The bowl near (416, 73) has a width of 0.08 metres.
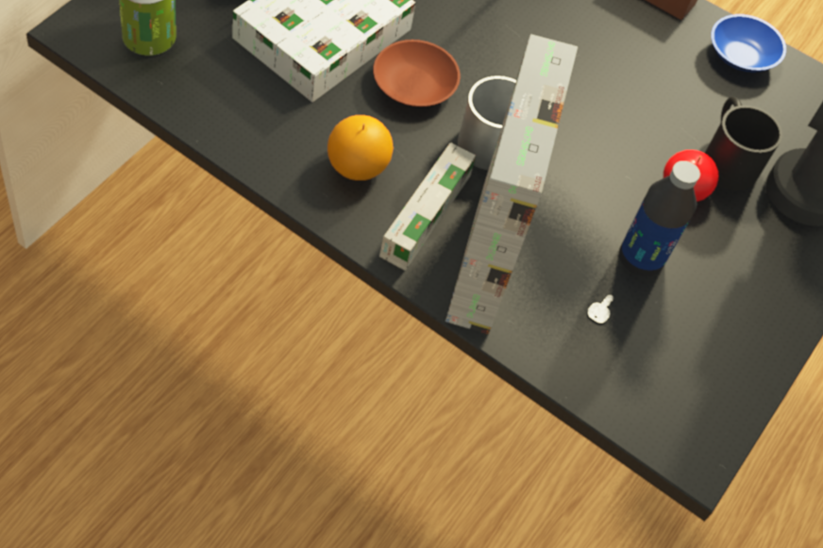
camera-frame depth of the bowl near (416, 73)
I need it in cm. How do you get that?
Actual size ≈ 8.0 cm (as stated)
Edge pixels: (374, 73), (459, 73)
Size in pixels = 459 - 374 = 85 px
Focal length ≈ 1240 px
Distance = focal length × actual size / size in pixels = 1240 × 8.0 / 85 = 116.7 cm
